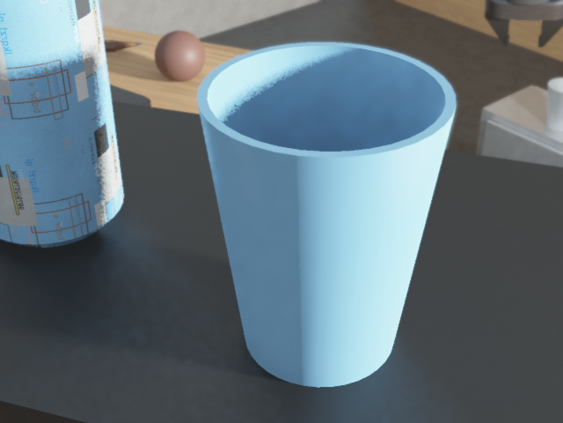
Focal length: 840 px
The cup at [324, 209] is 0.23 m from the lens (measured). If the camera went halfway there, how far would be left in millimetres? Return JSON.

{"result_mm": 115}

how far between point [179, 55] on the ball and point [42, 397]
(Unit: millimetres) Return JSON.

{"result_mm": 415}

